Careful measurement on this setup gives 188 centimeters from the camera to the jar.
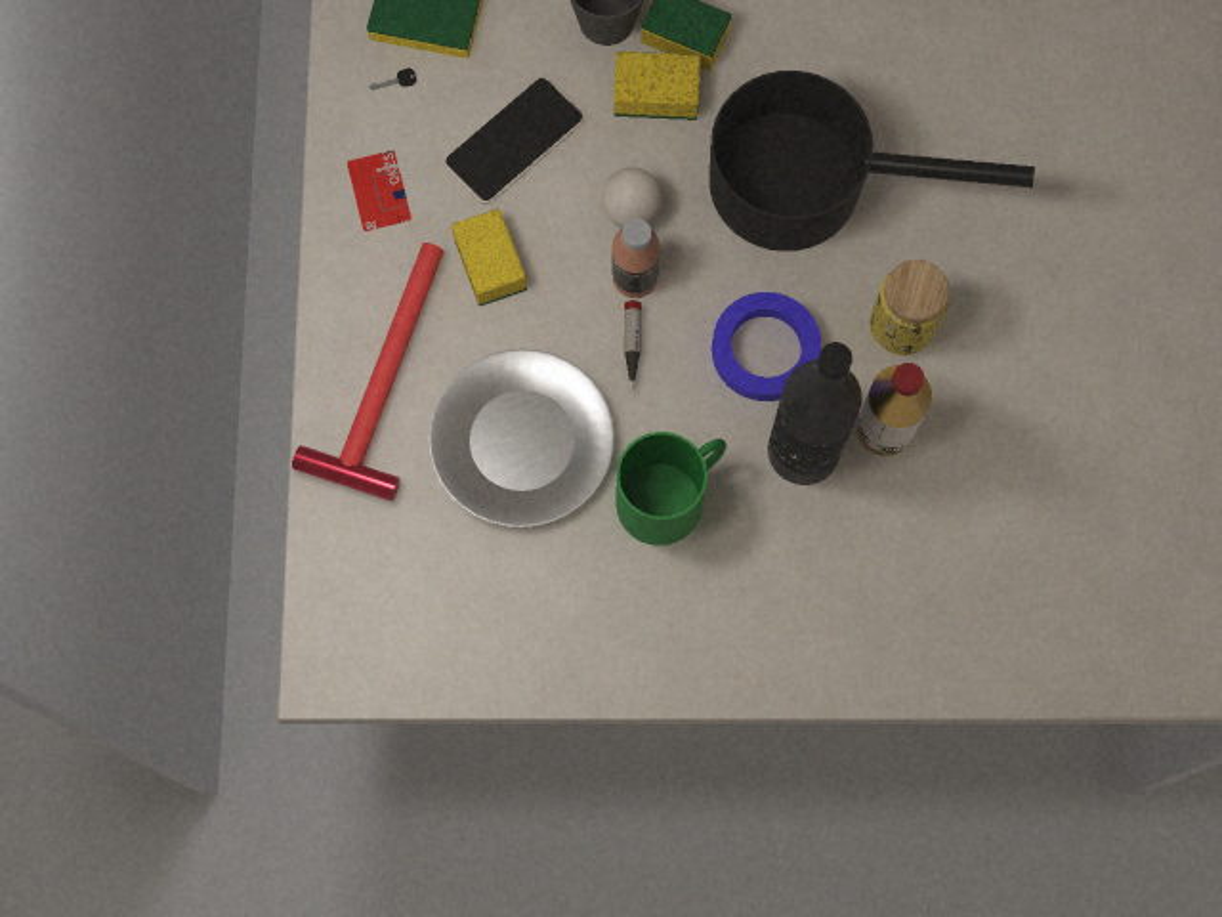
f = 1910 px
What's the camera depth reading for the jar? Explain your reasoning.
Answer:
Depth = 188.0 cm (as stated)
Answer: 188.0 cm
